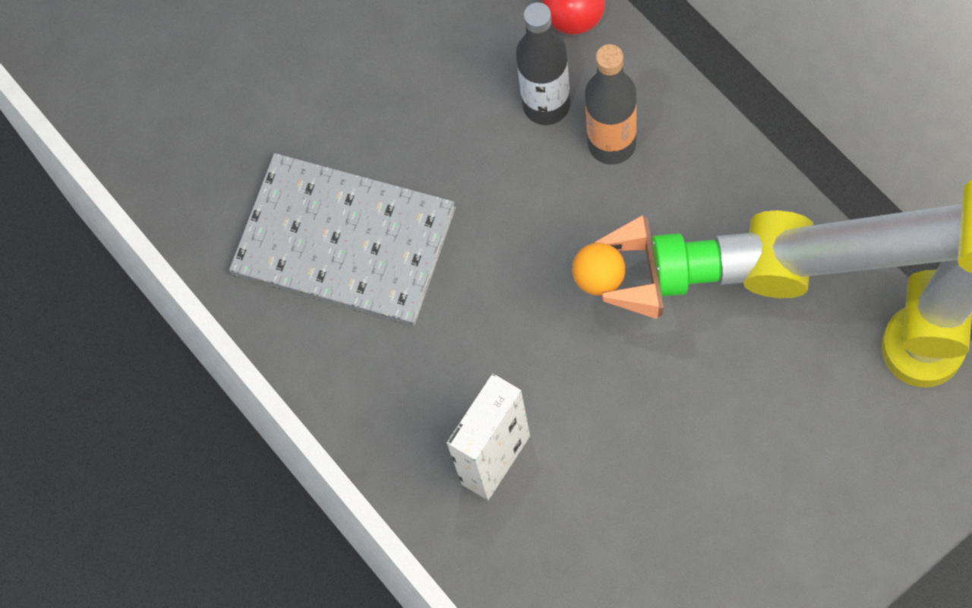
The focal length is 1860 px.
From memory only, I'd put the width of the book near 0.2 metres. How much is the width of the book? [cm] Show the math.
Distance ≈ 226.3 cm
Edge pixels: (324, 301), (360, 176)
Apparent size = √((360 − 324)² + (301 − 176)²) = 130 px
Real size = distance × apparent size ÷ focal length = 226.3 × 130 ÷ 1860 = 15.8 cm
